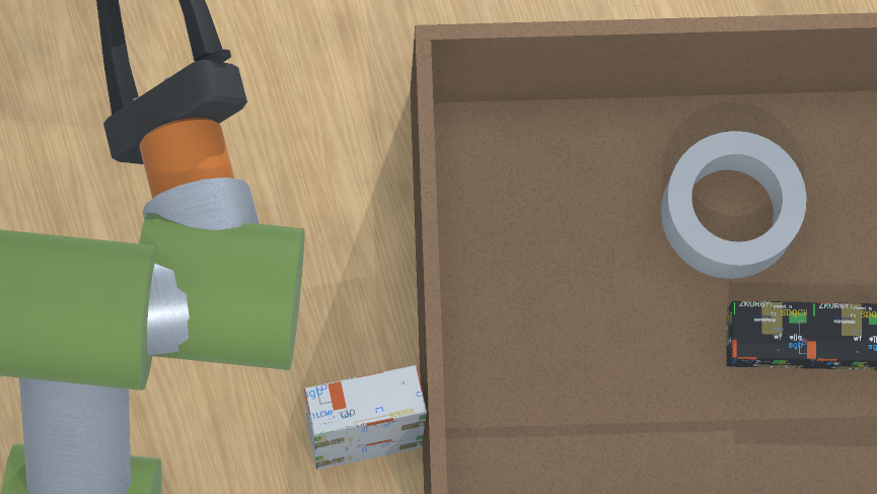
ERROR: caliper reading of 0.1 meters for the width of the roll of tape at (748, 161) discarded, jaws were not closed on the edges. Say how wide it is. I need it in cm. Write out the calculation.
Distance from the camera ≈ 216.4 cm
Opposite edges: (672, 174), (794, 235)
Size in the image = √((794 - 672)² + (235 - 174)²) = 136 px
Focal length ≈ 2590 px
True size = distance from the camera × size in the image / focal length = 216.4 × 136 / 2590 = 11.4 cm
